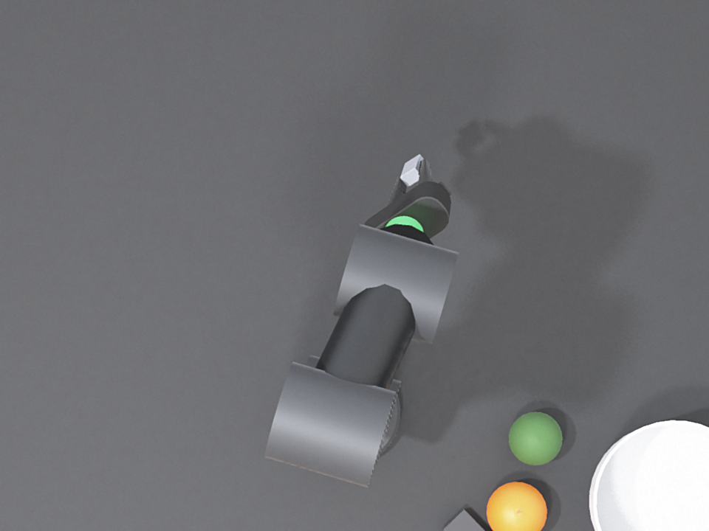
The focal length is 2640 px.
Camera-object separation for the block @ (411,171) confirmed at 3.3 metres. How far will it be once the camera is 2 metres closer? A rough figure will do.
1.3 metres
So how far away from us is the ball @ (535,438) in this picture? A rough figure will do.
3.4 metres
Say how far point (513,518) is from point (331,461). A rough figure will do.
0.6 metres
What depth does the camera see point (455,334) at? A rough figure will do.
3.5 metres
